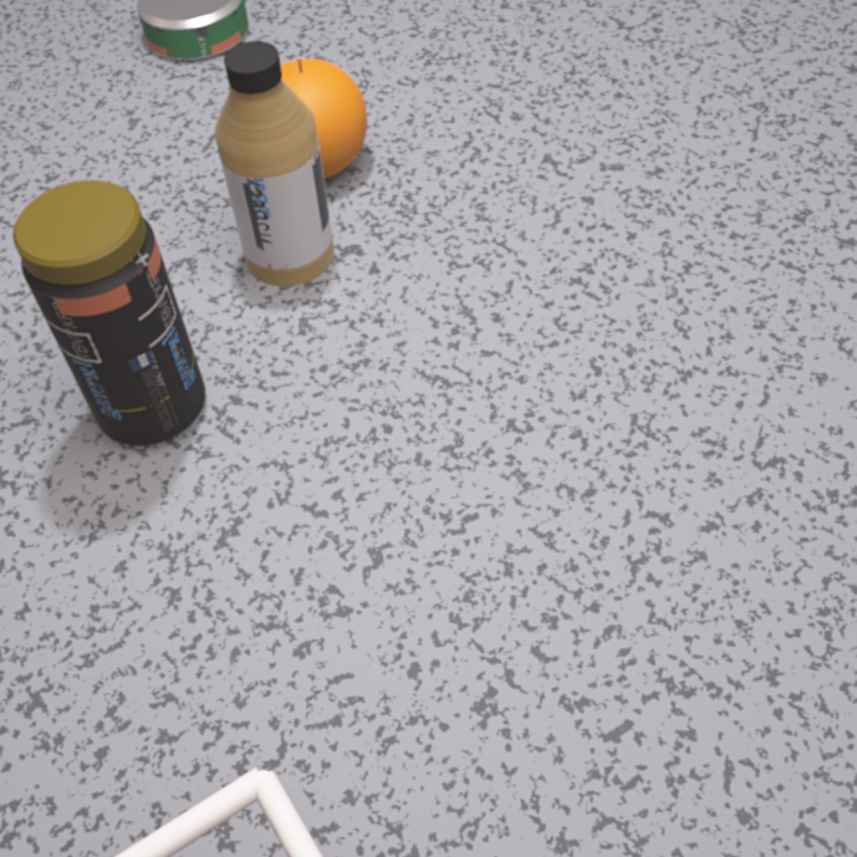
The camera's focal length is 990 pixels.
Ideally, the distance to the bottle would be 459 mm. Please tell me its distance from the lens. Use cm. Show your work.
True size ≈ 5.7 cm
Endpoints: (223, 174), (319, 152)
Apparent size = √((319 - 223)² + (174 - 152)²) = 98 px
Distance from the camera = focal length · true size / apparent size = 990 · 5.7 / 98 = 57.6 cm
